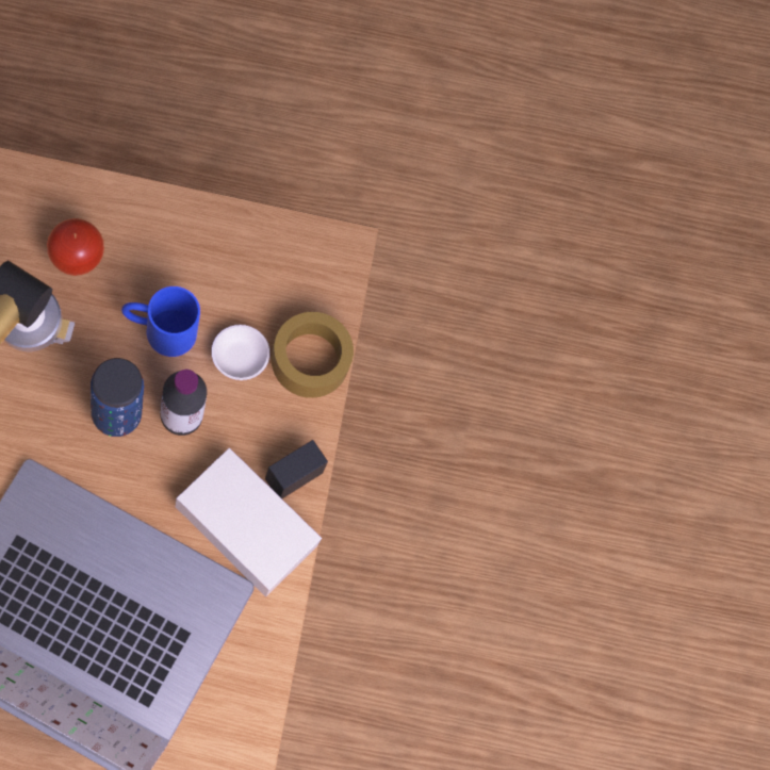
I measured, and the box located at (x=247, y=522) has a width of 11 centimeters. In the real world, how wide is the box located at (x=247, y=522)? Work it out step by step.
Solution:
True size ≈ 11.0 cm (as stated)
No estimate is needed, so the answer is 11.0 cm.
